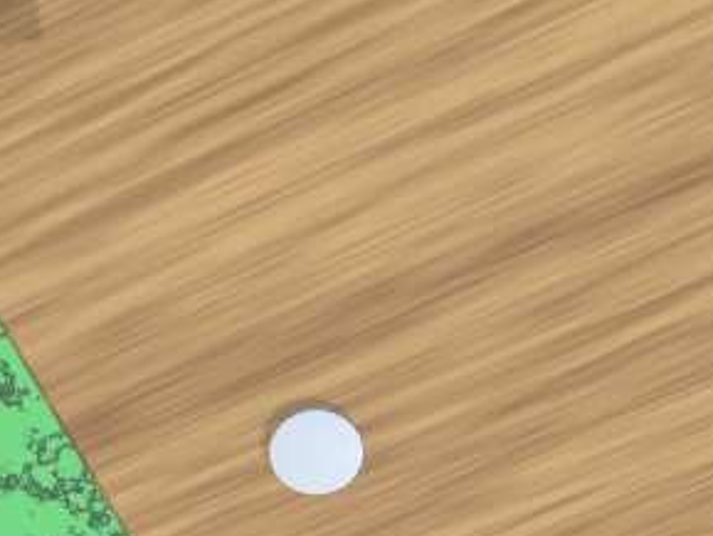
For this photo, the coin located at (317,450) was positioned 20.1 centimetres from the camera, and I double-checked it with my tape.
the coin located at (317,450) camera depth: 20.1 centimetres.
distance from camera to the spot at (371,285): 19.3 centimetres.
